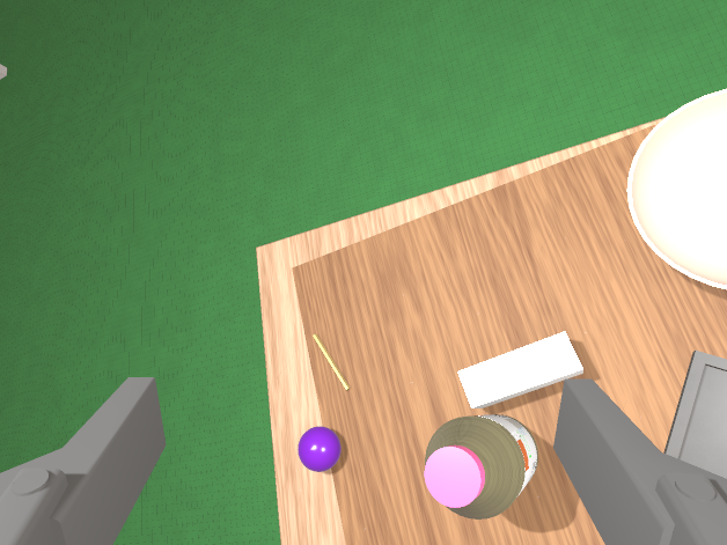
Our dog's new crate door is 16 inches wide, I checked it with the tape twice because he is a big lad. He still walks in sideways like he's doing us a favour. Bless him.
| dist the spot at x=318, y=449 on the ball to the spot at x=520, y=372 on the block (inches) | 7 |
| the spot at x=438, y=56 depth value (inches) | 56 |
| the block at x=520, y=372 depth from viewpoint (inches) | 15 |
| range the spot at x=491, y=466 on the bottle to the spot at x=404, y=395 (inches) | 7 |
